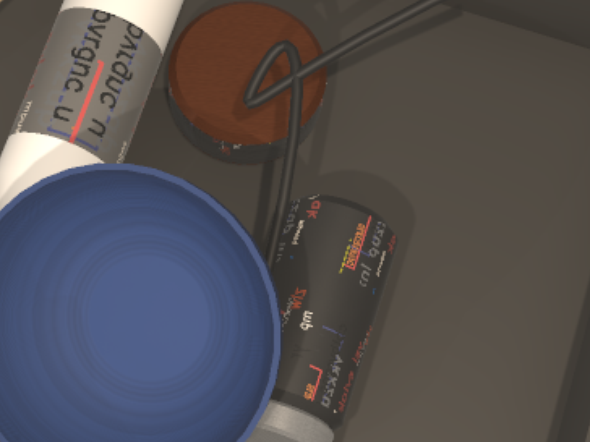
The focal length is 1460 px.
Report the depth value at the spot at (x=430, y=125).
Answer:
Approximately 81.7 cm.
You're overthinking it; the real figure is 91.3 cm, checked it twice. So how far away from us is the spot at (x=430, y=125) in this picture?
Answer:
91.3 cm.
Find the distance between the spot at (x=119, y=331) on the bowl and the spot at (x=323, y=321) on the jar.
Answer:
Approximately 11.3 cm.
